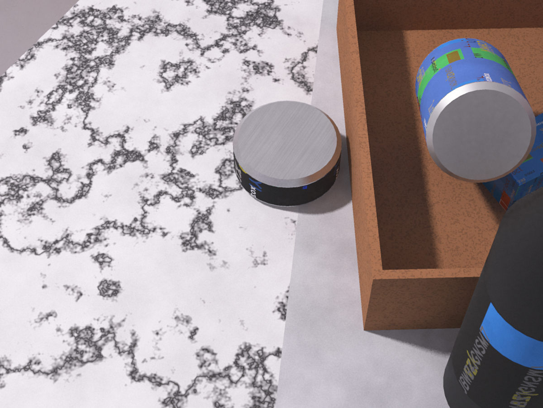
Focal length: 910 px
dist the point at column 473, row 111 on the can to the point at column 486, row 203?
124 mm
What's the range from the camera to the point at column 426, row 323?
648 mm
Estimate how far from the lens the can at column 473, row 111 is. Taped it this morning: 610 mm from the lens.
610 mm
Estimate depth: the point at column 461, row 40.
690 mm
